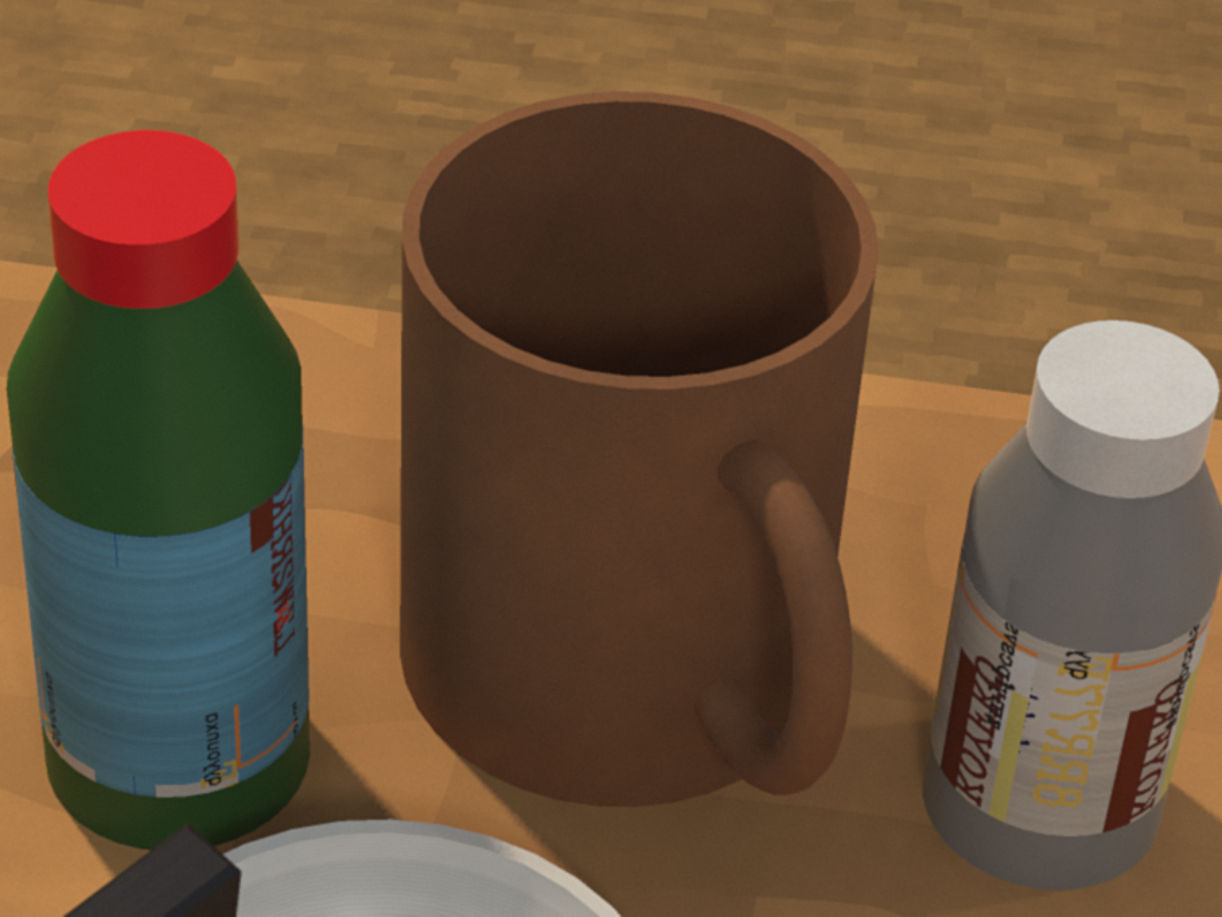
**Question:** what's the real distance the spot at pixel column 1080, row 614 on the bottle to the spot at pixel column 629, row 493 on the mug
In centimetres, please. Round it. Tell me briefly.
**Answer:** That's roughly 8 cm.

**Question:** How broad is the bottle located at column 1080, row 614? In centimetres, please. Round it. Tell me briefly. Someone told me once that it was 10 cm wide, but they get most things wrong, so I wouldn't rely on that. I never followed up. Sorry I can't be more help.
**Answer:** Looks like 4 cm.

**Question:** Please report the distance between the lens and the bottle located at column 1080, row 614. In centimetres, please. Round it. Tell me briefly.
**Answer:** About 53 cm.

